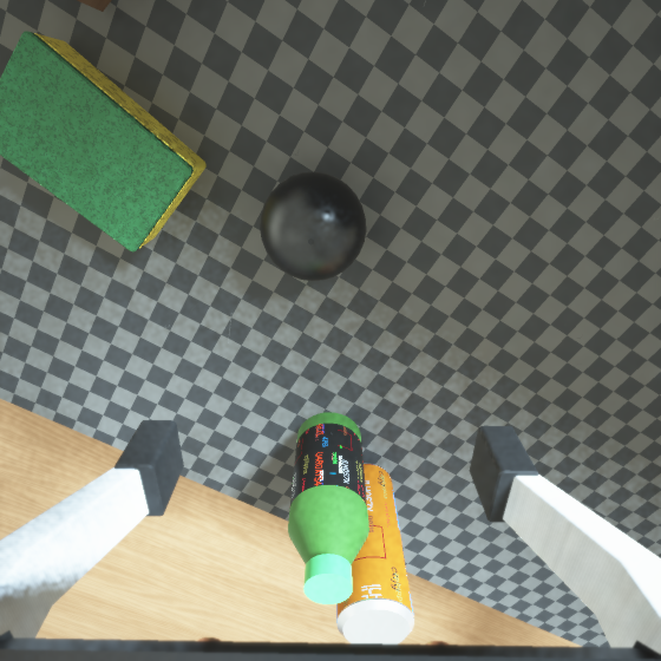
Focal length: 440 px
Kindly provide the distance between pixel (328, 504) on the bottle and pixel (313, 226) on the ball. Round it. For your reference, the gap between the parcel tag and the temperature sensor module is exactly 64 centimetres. Roughly 18 centimetres in a straight line.
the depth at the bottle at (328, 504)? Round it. Depth: 29 centimetres.
